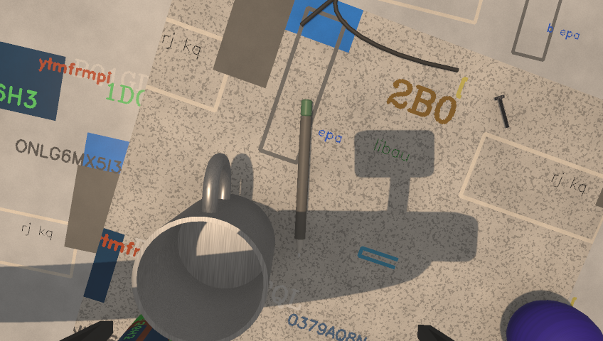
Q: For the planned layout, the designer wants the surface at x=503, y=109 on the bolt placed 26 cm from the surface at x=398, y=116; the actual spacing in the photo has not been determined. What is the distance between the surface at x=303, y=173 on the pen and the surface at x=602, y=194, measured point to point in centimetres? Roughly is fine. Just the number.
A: 26
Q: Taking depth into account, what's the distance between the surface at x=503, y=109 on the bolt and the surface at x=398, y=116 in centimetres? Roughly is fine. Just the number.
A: 8
